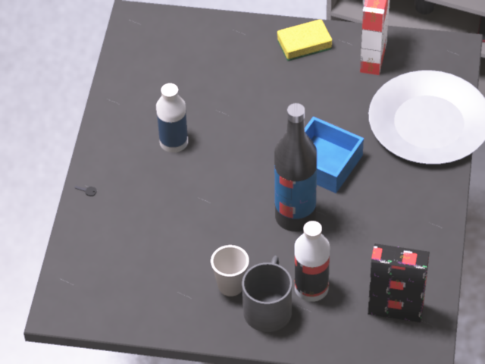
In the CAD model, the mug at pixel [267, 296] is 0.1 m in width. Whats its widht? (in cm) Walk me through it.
Real span = 10.0 cm (given)
Answer: 10.0 cm
